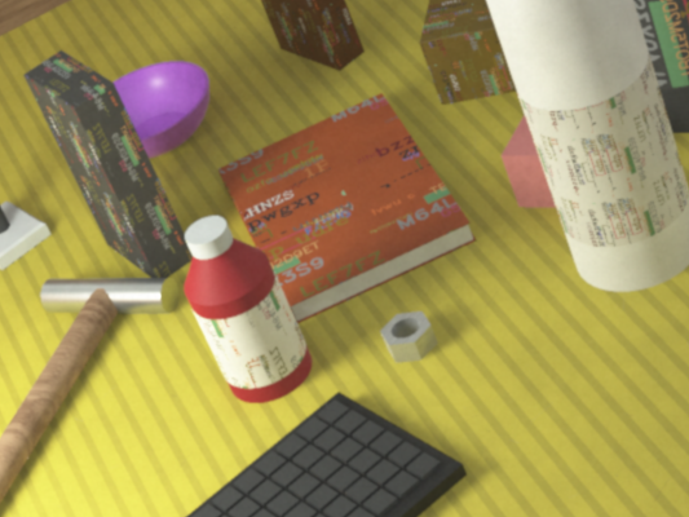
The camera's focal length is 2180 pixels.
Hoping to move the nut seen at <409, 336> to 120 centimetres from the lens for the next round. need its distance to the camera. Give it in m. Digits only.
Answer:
1.5
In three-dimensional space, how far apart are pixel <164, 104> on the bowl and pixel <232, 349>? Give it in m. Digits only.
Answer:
0.43
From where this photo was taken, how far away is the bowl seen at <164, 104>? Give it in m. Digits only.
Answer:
1.87
